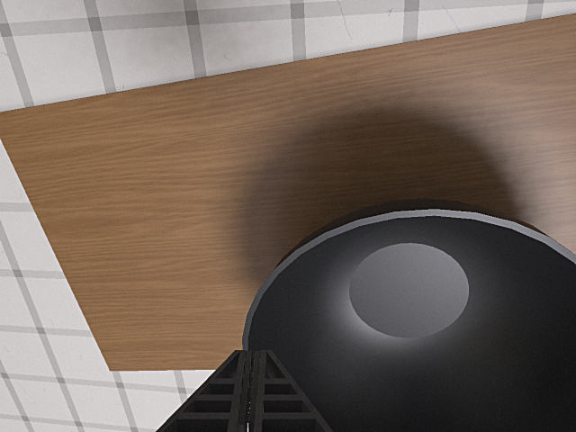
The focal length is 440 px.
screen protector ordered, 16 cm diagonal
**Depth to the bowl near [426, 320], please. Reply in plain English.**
The distance between the lens and the bowl near [426, 320] is 28.3 cm.

